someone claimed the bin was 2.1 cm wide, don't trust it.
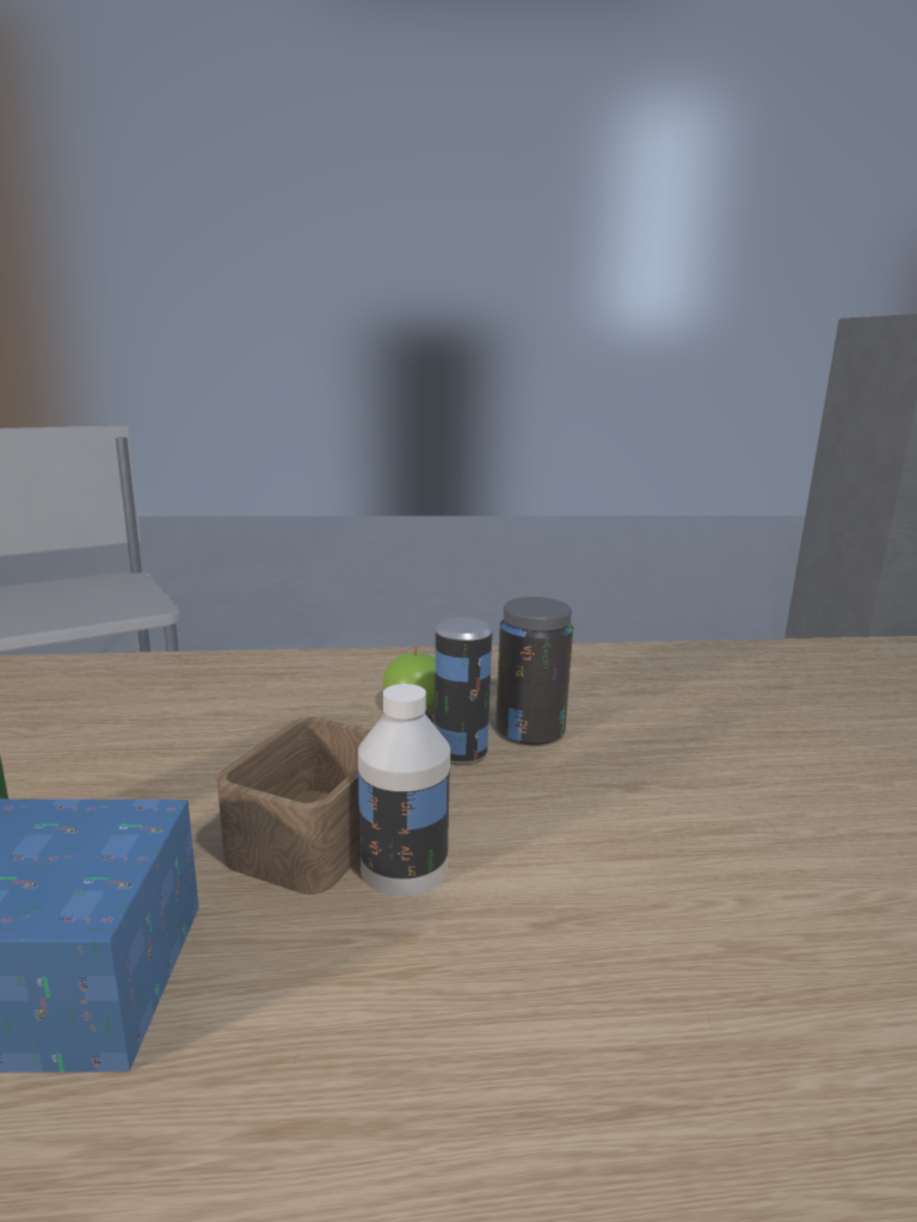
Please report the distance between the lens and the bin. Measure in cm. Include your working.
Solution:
Actual span ≈ 10.3 cm
Opposite edges: (218, 798), (359, 809)
Span in pixels = sqrt((359 - 218)^2 + (809 - 798)^2) = 141 px
Focal length ≈ 770 px
Depth = focal length * actual span / span in pixels = 770 * 10.3 / 141 = 56.2 cm
